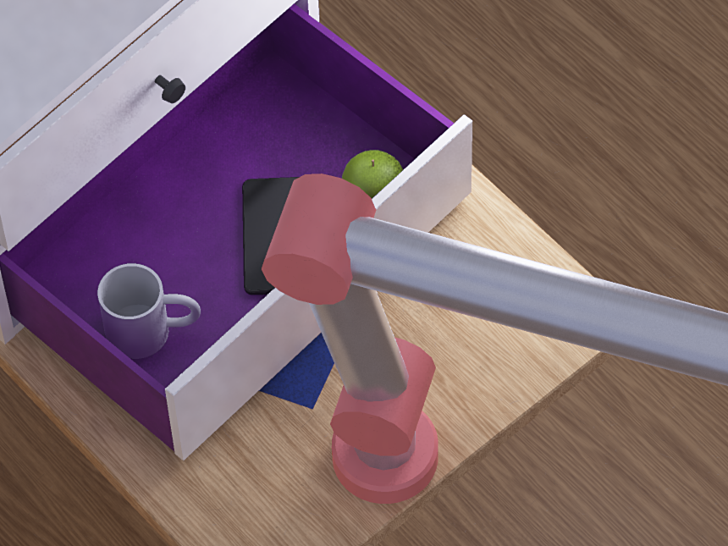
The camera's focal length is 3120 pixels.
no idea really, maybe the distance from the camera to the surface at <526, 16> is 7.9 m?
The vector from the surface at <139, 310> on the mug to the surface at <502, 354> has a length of 0.39 m.
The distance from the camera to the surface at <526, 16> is 4.28 m.
